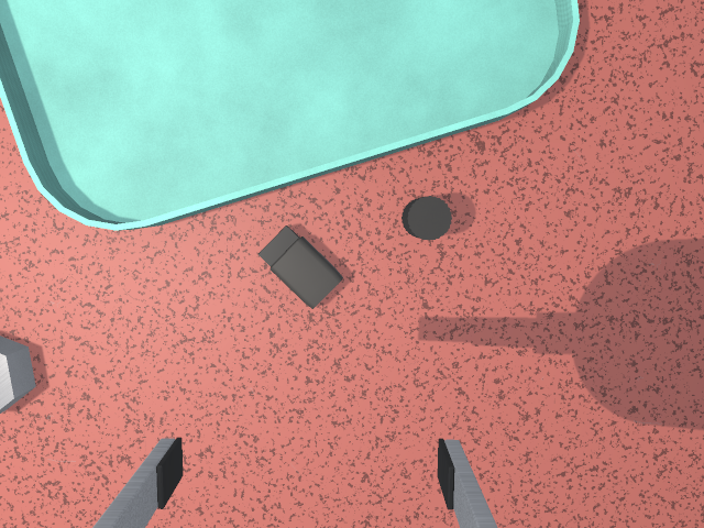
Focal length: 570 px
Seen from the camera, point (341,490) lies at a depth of 31.4 centimetres.
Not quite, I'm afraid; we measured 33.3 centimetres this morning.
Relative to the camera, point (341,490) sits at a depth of 33.3 centimetres.
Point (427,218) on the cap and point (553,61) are 11.5 centimetres apart.
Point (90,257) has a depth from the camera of 32.1 centimetres.
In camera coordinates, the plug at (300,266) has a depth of 30.6 centimetres.
